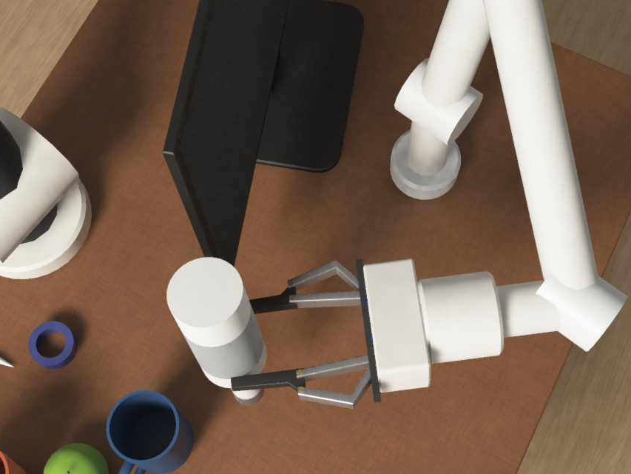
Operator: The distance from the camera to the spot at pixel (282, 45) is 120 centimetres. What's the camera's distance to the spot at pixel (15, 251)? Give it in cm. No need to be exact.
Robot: 110 centimetres.
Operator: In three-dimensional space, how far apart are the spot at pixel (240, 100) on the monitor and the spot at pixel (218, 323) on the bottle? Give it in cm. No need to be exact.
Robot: 23 centimetres.
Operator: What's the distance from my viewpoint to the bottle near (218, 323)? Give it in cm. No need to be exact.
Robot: 77 centimetres.
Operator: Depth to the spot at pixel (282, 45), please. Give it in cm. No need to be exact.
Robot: 120 centimetres.
